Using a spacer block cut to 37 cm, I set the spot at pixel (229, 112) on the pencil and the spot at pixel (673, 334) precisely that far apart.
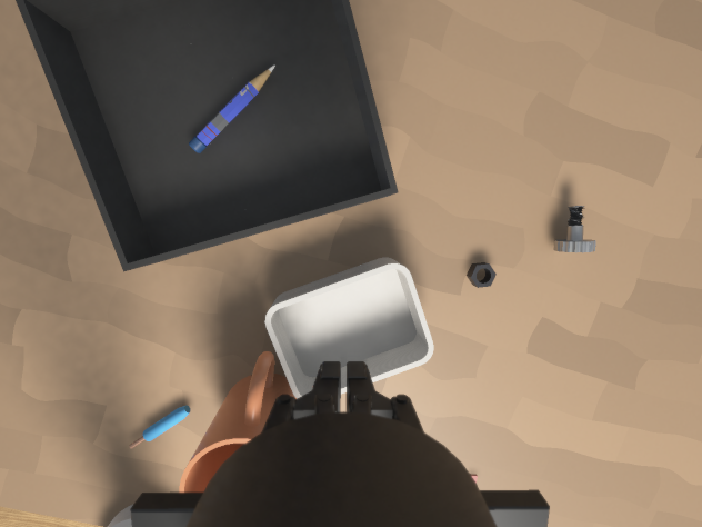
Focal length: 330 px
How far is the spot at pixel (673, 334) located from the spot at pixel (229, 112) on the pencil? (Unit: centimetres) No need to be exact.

37 cm.

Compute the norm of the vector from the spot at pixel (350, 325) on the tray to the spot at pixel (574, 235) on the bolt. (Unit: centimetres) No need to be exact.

17 cm.

